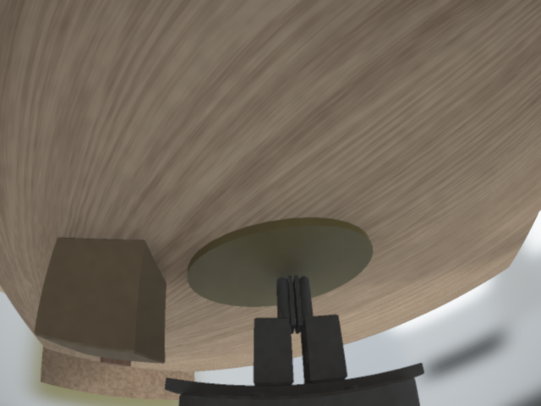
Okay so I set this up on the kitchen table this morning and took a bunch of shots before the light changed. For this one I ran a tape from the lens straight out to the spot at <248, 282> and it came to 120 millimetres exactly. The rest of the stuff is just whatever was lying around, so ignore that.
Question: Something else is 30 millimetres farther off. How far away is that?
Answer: That comes to 150 millimetres.

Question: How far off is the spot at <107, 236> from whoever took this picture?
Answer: 82 millimetres.

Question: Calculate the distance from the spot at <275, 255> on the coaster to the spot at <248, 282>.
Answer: 30 millimetres

